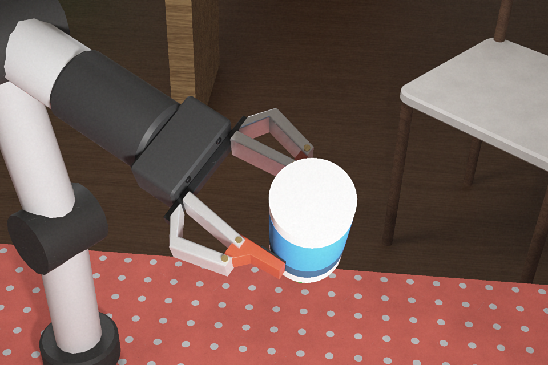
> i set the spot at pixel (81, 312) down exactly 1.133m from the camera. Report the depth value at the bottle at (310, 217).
0.604m
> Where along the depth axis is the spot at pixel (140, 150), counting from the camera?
0.706m
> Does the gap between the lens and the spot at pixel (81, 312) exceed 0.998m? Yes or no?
yes
